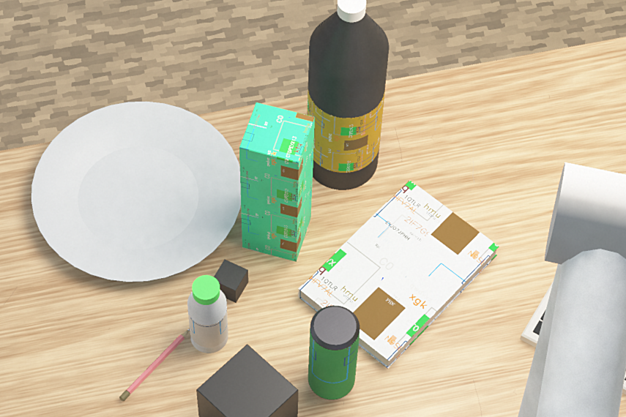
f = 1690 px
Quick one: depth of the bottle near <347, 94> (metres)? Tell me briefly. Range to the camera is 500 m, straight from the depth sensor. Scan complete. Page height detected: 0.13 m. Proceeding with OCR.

Roughly 1.9 m. The 500 m figure must have the wrong number or unit.

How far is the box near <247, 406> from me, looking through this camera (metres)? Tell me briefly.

It's about 1.8 m away.

